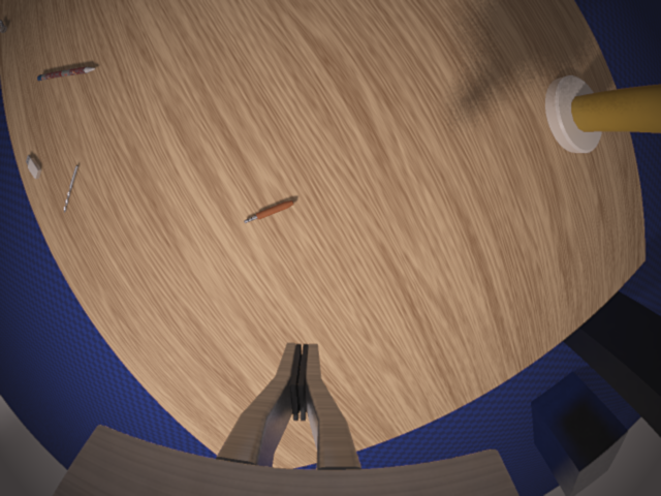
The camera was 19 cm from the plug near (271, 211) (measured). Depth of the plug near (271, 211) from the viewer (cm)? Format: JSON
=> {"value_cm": 19}
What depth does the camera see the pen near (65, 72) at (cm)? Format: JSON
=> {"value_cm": 14.7}
